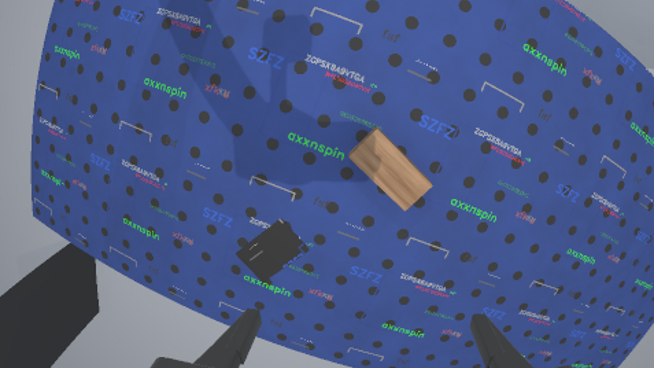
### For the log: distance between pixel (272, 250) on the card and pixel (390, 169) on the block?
I get 7.2 in.

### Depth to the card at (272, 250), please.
It's 16.3 in away.

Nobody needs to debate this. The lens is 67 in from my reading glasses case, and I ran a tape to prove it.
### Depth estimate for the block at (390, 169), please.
It's roughly 13.6 in from the lens.

